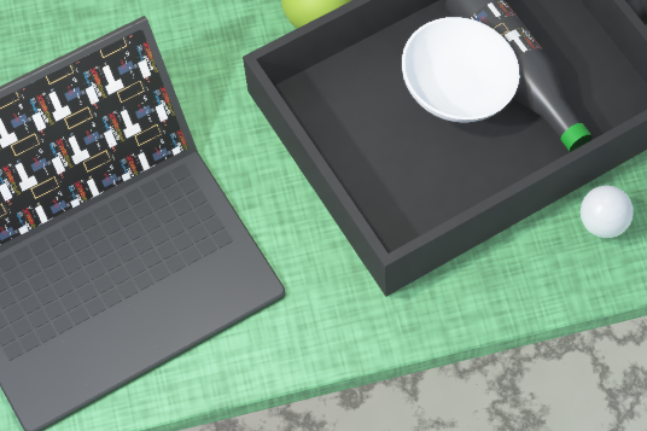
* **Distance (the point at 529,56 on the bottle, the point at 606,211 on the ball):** 20 centimetres
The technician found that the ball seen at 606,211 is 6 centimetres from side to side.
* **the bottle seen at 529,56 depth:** 224 centimetres
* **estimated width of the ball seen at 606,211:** 6 centimetres
